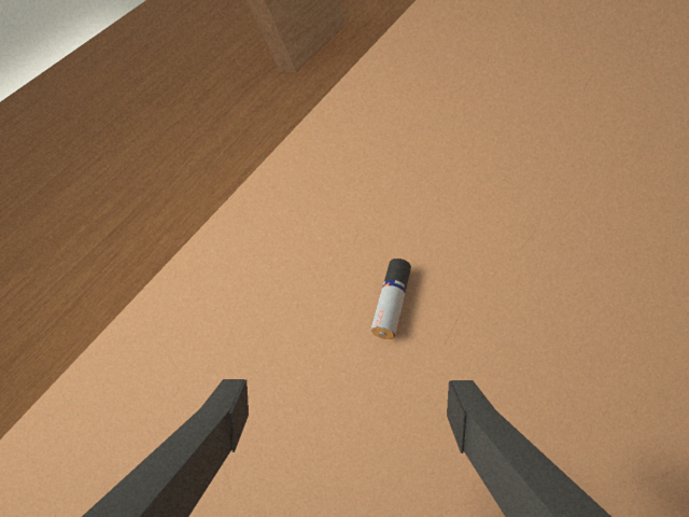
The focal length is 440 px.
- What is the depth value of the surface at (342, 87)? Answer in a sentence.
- That's 472 millimetres.
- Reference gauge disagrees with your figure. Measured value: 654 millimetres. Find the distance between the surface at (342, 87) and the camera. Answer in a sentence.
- That's given as 654 millimetres.
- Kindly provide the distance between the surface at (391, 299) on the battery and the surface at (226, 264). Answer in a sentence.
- It comes to 213 millimetres.
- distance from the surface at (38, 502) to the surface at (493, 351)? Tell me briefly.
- 393 millimetres
